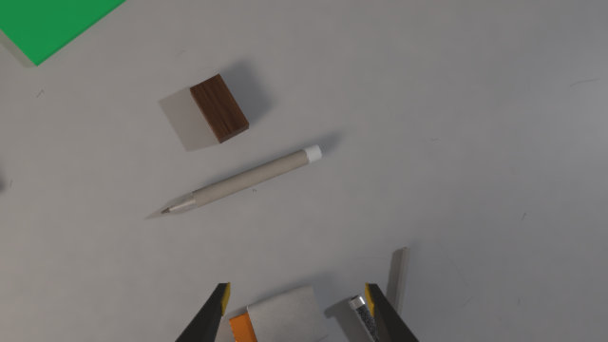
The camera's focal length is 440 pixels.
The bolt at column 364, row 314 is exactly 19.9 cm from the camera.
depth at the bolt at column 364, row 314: 19.9 cm
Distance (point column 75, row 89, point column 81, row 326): 10.6 cm
